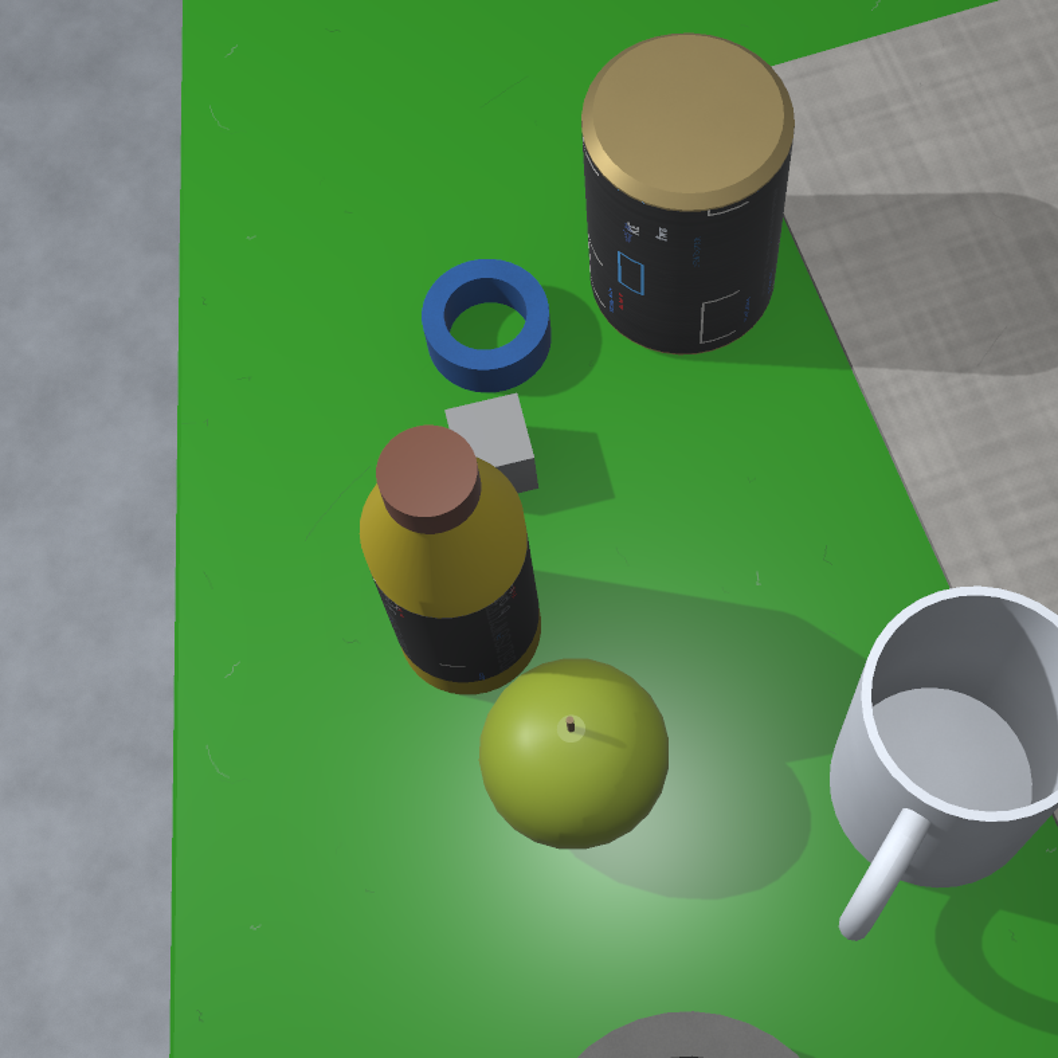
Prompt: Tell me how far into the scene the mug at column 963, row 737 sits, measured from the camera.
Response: ~618 millimeters

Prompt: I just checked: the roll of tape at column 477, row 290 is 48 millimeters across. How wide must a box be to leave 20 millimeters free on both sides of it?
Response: 88 millimeters

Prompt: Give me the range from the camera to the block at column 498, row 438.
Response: ~633 millimeters

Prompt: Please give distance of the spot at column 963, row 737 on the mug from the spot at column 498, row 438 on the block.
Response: ~199 millimeters

